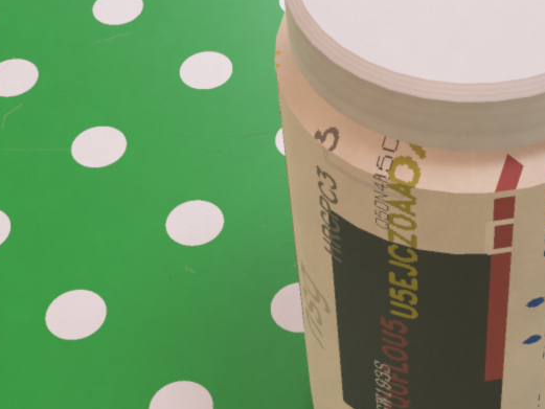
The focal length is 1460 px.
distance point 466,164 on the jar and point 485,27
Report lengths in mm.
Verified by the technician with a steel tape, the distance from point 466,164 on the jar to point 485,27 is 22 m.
About 22 mm, going by the photo. Is 22 m a typo?
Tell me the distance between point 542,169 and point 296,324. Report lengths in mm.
Looks like 130 mm.
